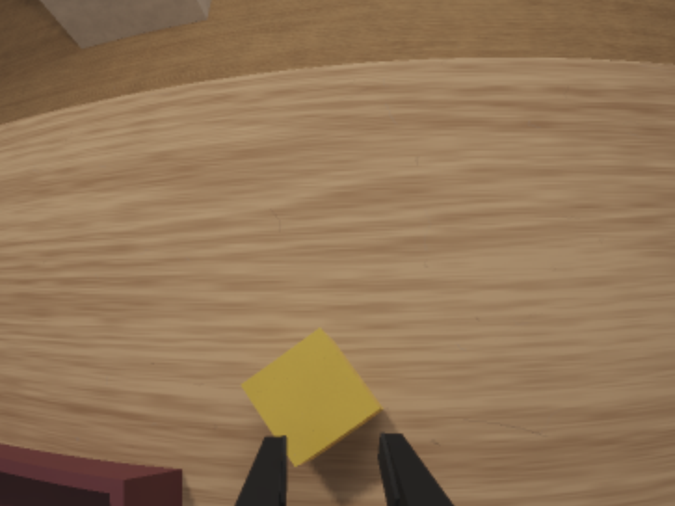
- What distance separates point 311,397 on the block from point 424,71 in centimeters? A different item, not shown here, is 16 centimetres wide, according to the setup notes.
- 17 cm
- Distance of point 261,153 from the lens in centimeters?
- 24 cm
